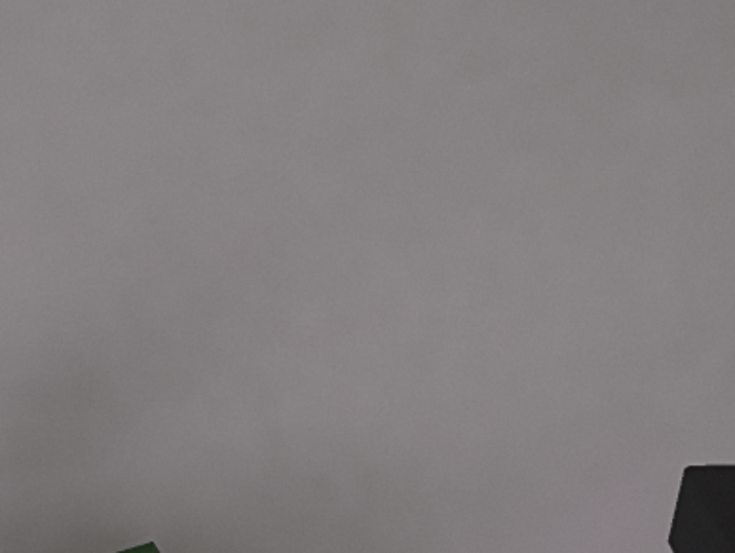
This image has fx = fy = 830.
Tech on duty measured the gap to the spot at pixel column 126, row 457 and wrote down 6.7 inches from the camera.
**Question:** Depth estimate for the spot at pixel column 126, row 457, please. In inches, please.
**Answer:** 6.7 inches

